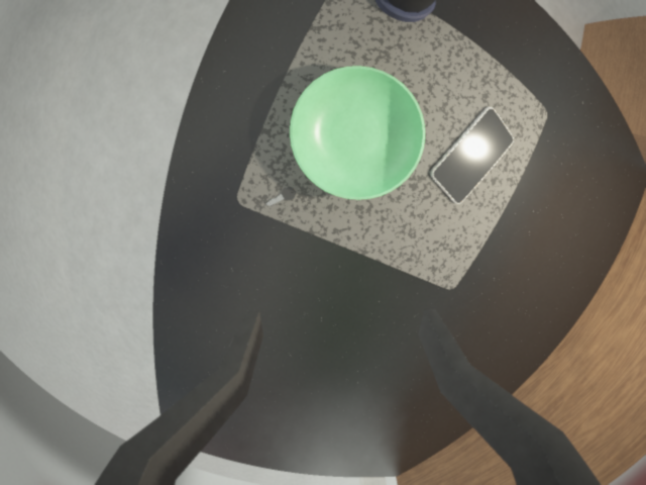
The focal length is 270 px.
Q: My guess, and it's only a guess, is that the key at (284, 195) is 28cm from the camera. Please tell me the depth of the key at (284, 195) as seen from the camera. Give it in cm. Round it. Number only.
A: 38
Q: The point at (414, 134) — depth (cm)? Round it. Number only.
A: 33
